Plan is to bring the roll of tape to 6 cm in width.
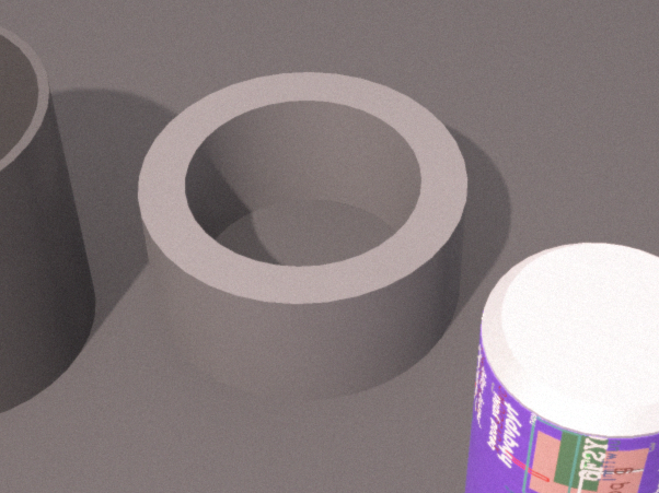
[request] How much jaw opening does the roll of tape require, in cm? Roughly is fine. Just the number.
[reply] 10
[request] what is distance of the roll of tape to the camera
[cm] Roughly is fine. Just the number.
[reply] 41
